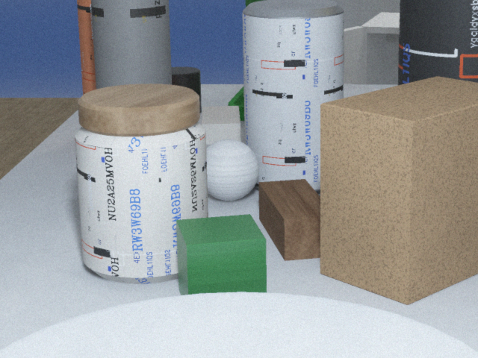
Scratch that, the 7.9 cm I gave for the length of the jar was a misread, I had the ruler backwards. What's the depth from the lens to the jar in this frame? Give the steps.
Real size: about 10.8 cm
Edge pixels: (138, 84), (144, 283)
Size in pixels = sqrt((144 - 138)^2 + (283 - 84)^2) = 199 px
Focal length: about 1050 px
Depth = focal length * real size / size in pixels = 1050 * 10.8 / 199 = 57.0 cm
